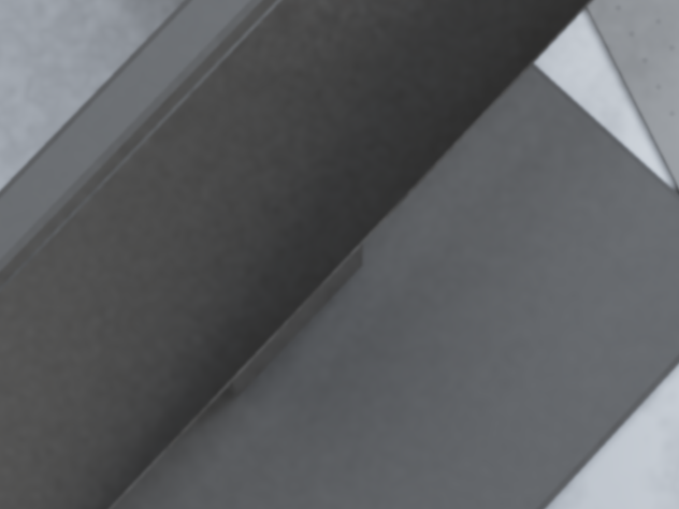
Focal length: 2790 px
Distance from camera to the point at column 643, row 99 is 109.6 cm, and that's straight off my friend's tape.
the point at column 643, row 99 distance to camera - 109.6 cm
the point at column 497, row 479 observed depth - 106.1 cm
